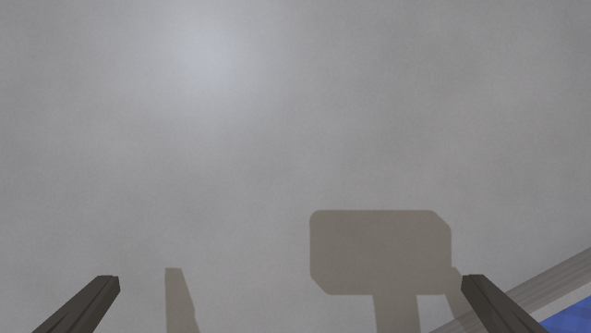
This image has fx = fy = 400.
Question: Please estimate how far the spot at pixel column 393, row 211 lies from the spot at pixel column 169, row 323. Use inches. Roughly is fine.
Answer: 3 inches.

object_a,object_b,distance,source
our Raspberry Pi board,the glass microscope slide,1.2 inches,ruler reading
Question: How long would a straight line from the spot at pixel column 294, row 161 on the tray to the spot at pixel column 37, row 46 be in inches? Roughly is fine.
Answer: 4 inches.

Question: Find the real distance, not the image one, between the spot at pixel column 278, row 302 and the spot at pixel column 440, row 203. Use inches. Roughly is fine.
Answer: 3 inches.

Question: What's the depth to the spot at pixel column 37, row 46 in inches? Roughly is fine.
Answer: 5 inches.

